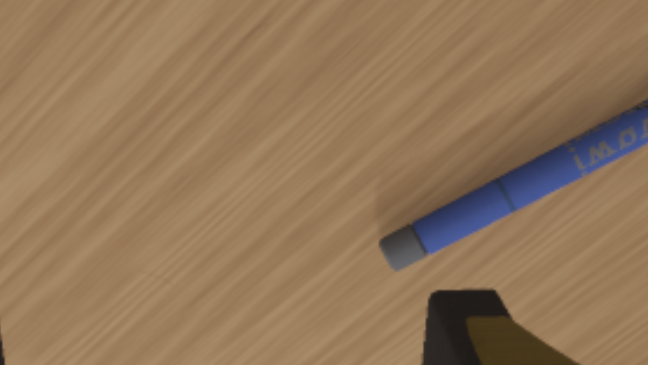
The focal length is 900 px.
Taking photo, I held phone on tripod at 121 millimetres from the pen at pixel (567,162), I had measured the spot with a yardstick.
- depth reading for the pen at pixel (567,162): 121 millimetres
